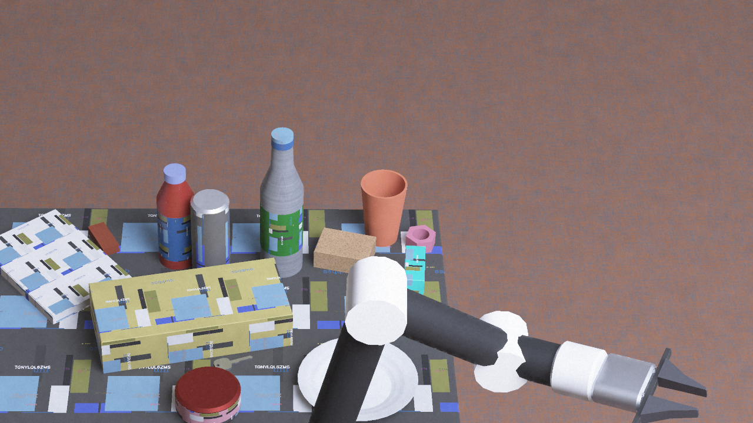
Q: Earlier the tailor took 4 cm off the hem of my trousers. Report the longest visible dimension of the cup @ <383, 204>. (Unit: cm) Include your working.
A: Depth ≈ 268.0 cm
Opposite edges: (384, 170), (384, 246)
Span in the image = 246 − 170 = 76 px
Focal length ≈ 1870 px
True span = depth × span in the image / focal length = 268.0 × 76 / 1870 = 10.9 cm
